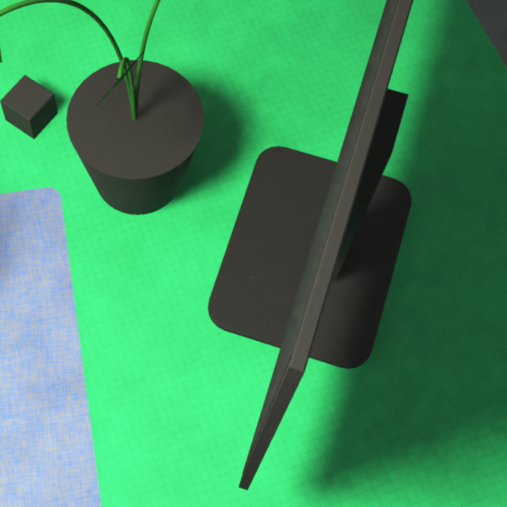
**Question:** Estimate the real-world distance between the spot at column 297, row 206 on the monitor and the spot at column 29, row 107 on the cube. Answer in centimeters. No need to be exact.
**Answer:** 30 centimetres

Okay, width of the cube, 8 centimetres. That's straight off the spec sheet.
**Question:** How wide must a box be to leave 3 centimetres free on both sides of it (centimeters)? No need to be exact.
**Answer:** 14 centimetres

